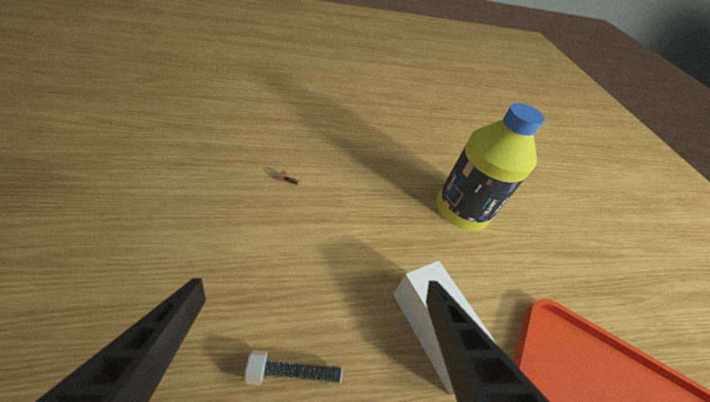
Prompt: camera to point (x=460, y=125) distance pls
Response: 48.7 cm.

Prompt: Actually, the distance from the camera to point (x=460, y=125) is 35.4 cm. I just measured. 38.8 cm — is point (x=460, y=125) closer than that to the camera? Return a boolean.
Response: True

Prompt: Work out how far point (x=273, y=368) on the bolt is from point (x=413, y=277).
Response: 8.8 cm.

